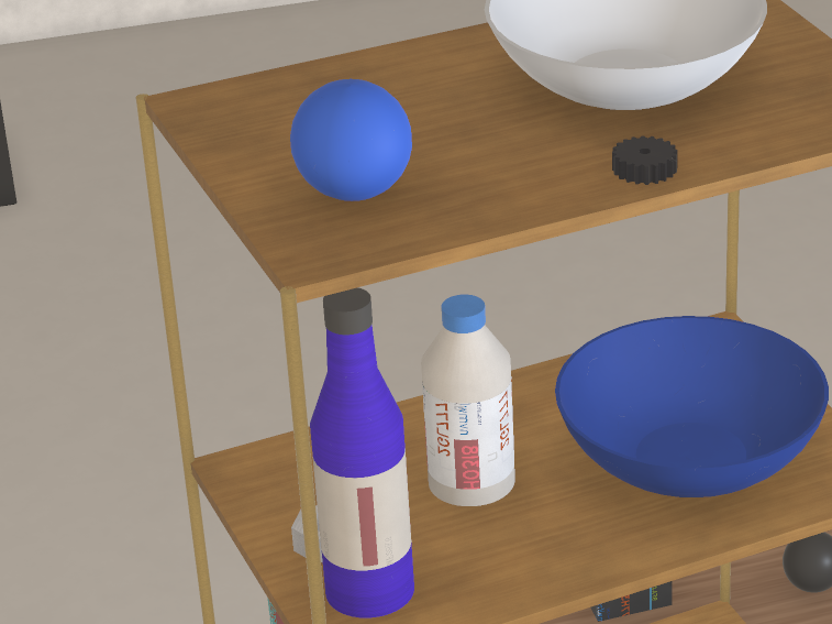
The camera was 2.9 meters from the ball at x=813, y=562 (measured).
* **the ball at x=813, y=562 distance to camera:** 2.9 meters.
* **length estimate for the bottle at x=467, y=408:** 0.21 meters.
